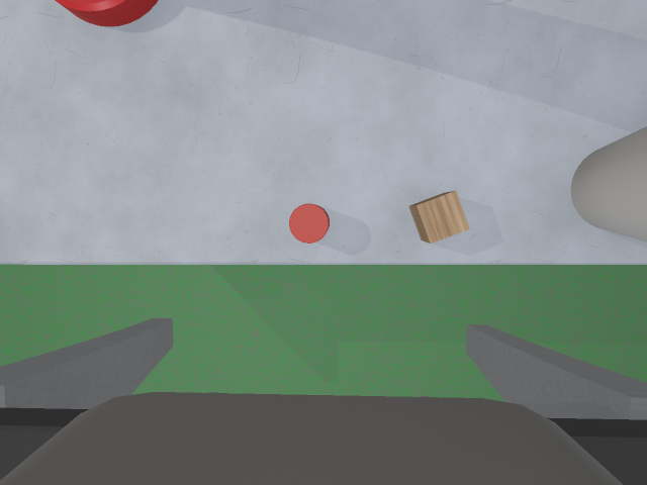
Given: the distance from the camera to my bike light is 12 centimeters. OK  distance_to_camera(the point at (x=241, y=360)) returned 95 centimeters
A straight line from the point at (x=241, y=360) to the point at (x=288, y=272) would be 27.5 centimeters long.
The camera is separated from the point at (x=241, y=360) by 95 centimeters.
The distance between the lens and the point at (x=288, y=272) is 92.2 centimeters.
